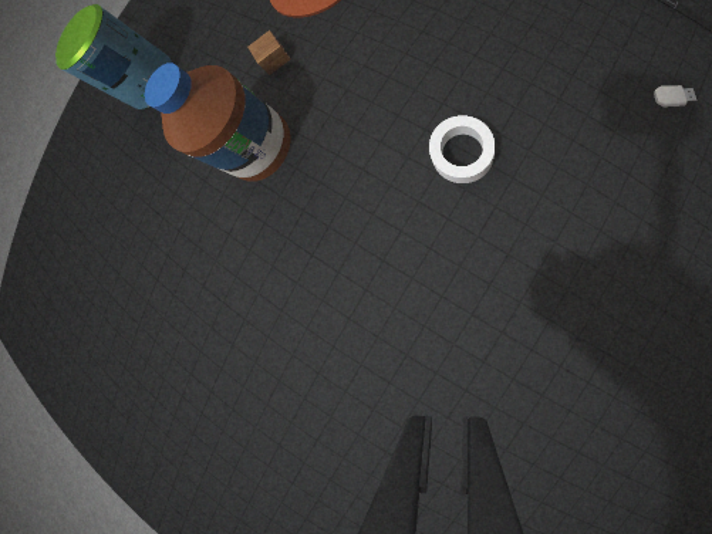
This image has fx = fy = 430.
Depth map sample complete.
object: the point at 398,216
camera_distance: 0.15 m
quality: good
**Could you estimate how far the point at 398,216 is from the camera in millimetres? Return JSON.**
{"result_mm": 150}

